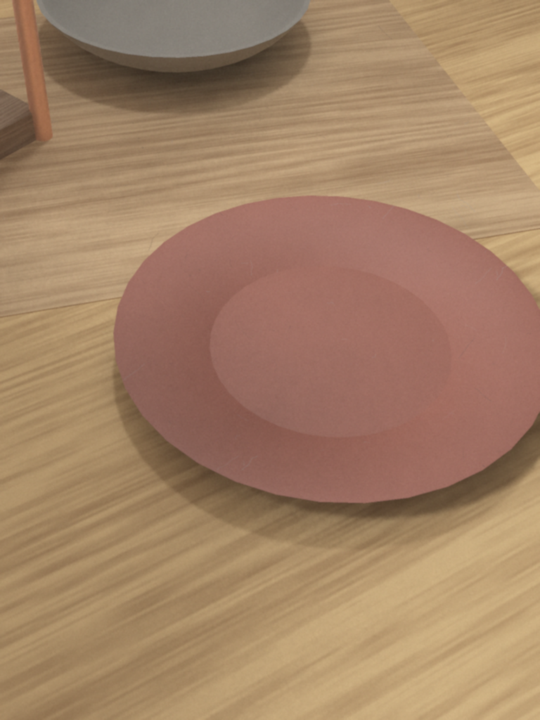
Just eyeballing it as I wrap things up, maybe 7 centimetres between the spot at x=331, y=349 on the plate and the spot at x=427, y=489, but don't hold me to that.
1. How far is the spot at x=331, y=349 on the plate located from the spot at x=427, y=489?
roughly 8 centimetres
